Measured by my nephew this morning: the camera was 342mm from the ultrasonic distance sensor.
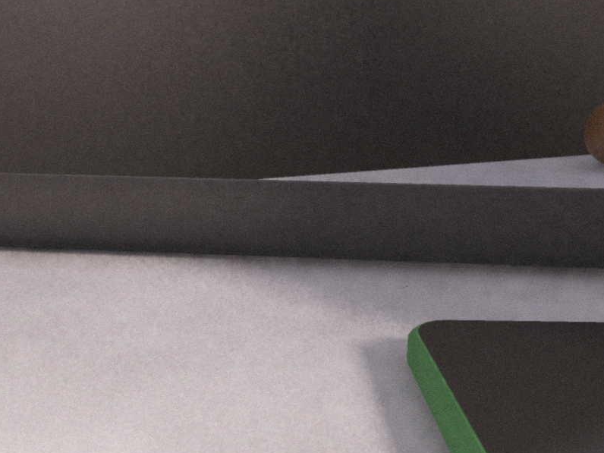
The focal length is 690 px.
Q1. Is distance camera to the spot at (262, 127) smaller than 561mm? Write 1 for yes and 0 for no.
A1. 1

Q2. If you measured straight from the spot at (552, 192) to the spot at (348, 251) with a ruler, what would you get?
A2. 64mm

